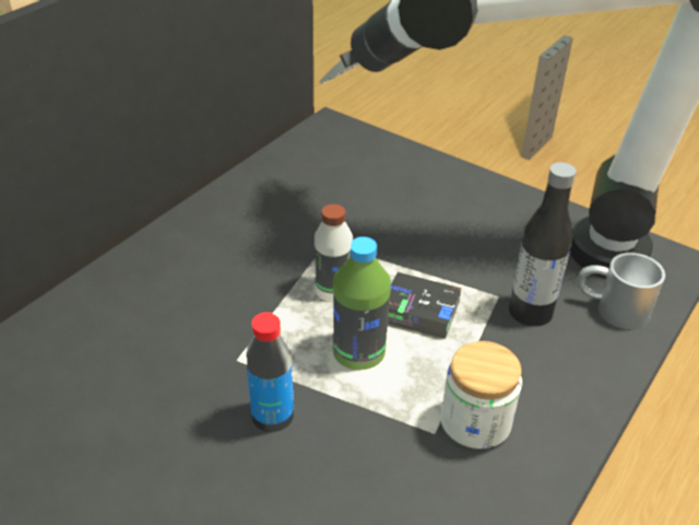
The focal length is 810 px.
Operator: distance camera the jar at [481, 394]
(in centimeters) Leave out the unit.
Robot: 87.2
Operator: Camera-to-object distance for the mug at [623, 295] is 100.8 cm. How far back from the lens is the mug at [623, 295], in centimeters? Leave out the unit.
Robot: 100.8
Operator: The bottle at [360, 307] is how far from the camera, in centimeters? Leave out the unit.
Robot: 90.8
